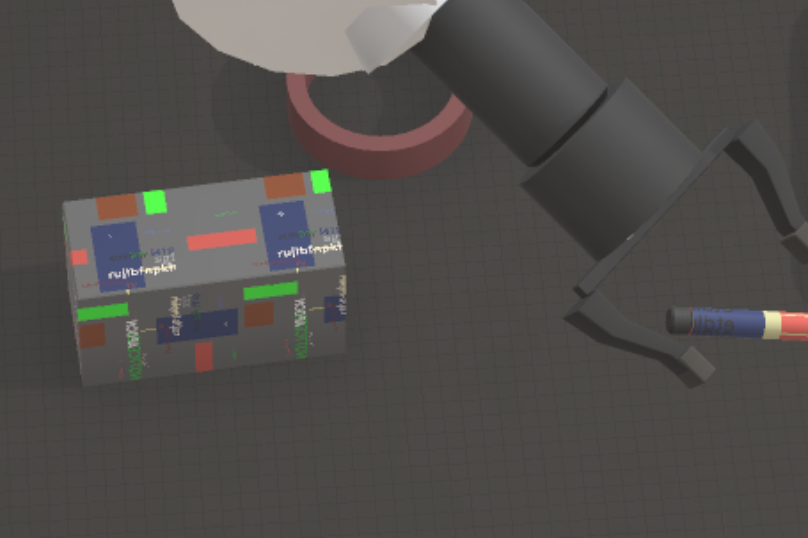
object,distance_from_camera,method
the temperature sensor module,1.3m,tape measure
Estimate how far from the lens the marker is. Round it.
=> 2.1m.
